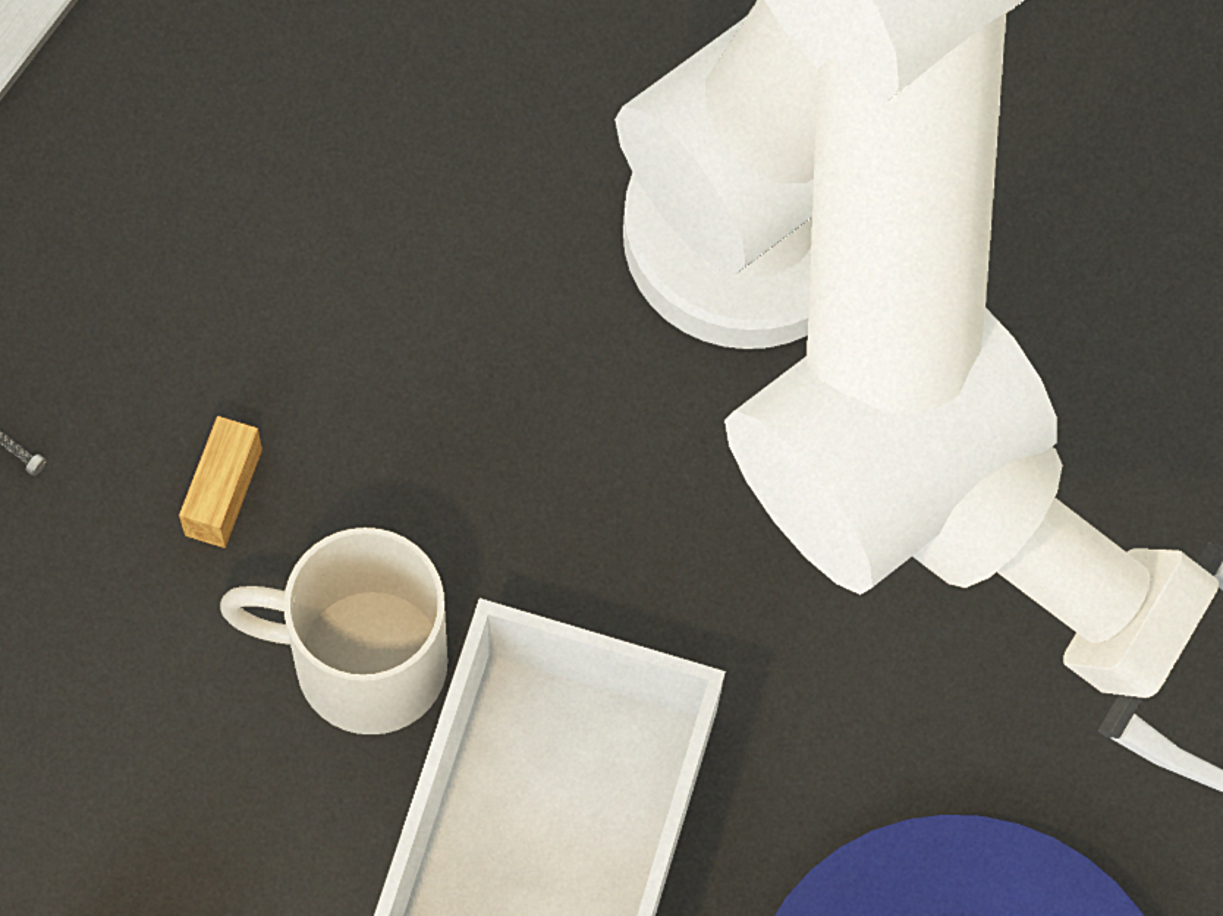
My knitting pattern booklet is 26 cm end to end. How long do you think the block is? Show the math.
Distance from the camera ≈ 173.3 cm
Edge pixels: (199, 537), (243, 424)
Span in the image = √((243 - 199)² + (537 - 424)²) = 121 px
Focal length ≈ 3290 px
Physical span = distance from the camera · span in the image / focal length = 173.3 · 121 / 3290 = 6.4 cm
